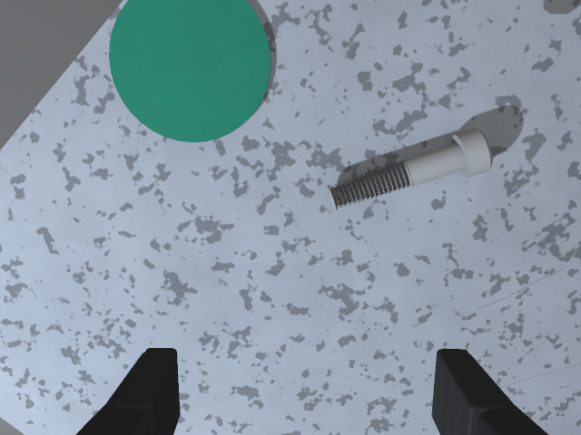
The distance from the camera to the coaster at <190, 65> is 11 inches.
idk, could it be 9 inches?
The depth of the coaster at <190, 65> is 11 inches.
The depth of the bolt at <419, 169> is 11 inches.
